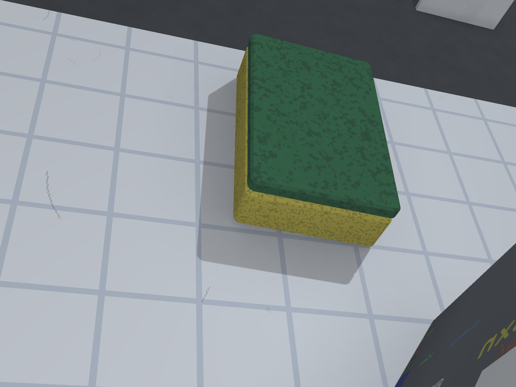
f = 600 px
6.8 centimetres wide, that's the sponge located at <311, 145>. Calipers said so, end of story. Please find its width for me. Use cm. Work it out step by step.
Real span ≈ 6.8 cm (given)
Answer: 6.8 cm
